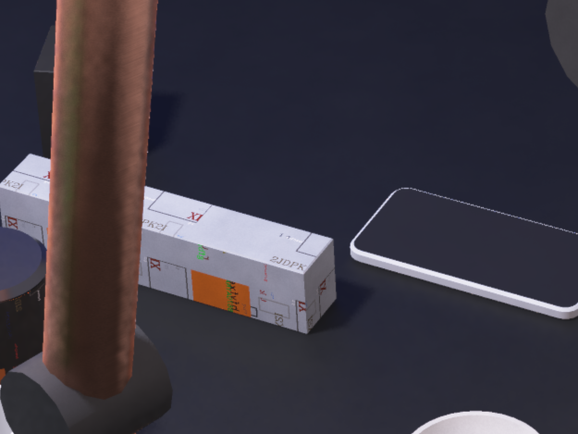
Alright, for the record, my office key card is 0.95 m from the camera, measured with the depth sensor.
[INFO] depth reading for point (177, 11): 2.18 m
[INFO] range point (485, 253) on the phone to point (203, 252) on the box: 0.17 m
